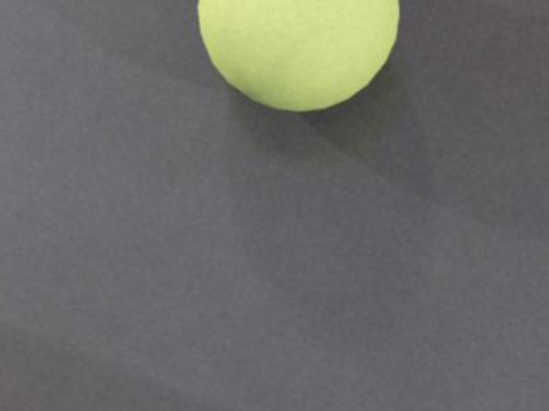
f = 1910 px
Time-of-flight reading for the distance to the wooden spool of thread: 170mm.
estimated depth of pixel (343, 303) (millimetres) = 781
